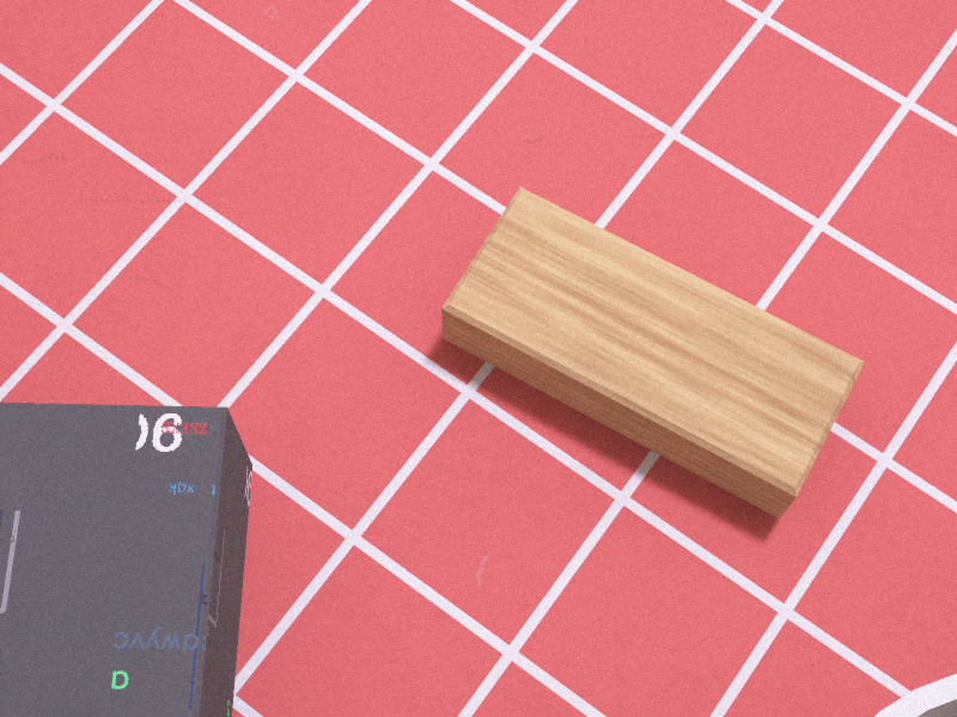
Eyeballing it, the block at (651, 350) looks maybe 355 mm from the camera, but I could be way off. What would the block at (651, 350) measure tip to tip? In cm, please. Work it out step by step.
Depth ≈ 29.6 cm
Edges: (476, 255), (824, 441)
Size in the image = √((824 - 476)² + (441 - 255)²) = 395 px
Focal length ≈ 1420 px
Actual size = depth · size in the image / focal length = 29.6 · 395 / 1420 = 8.2 cm
